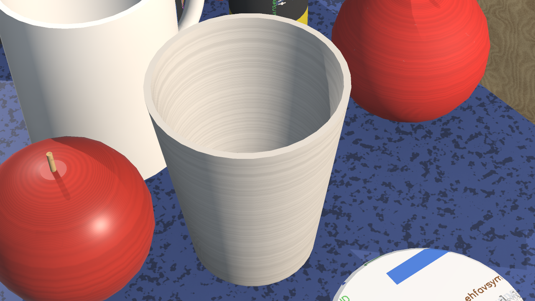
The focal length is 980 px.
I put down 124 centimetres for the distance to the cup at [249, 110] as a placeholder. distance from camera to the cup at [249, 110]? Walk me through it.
Physical size ≈ 7.9 cm
Edges: (170, 174), (344, 116)
Apparent size = √((344 − 170)² + (174 − 116)²) = 183 px
Distance from the camera = focal length × physical size ÷ apparent size = 980 × 7.9 ÷ 183 = 42.3 cm
